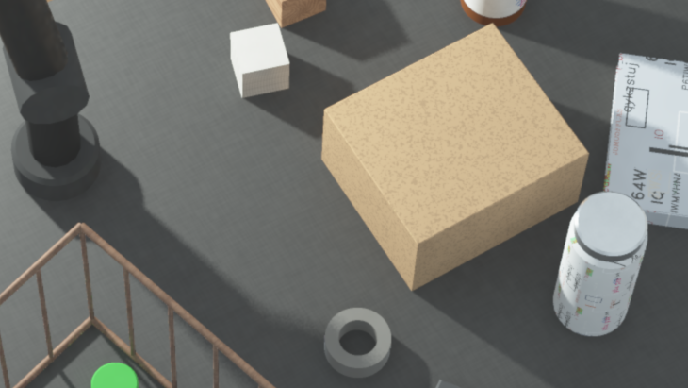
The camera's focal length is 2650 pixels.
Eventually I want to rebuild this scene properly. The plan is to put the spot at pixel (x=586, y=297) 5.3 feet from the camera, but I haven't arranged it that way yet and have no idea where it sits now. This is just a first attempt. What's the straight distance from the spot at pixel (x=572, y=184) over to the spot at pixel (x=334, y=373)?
0.8 feet
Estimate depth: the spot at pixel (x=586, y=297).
7 feet
